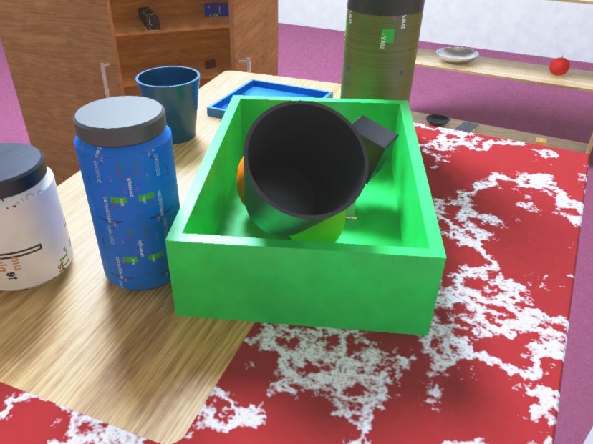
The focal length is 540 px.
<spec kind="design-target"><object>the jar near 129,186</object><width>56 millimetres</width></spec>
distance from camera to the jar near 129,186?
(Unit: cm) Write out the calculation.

Actual size ≈ 7.0 cm
Edge pixels: (88, 203), (177, 182)
Size in pixels = sqrt((177 - 88)^2 + (203 - 182)^2) = 91 px
Depth = focal length * actual size / size in pixels = 540 * 7.0 / 91 = 41.5 cm
